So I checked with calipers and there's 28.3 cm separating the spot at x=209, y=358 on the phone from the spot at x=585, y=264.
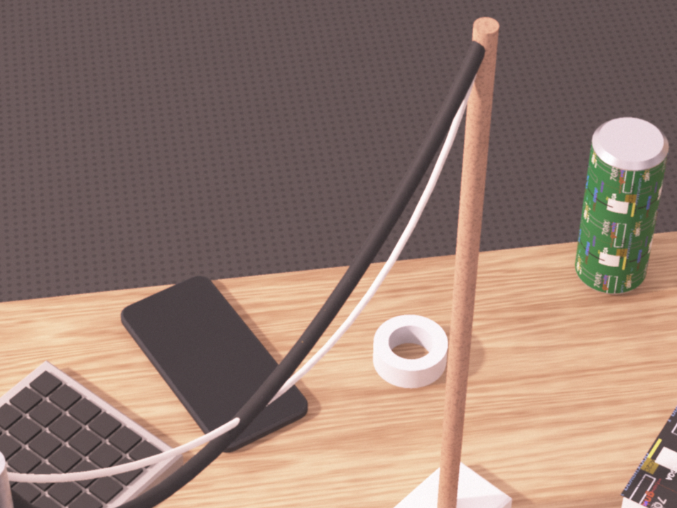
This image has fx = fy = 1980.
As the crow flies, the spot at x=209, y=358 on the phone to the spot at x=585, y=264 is 28.3 cm.
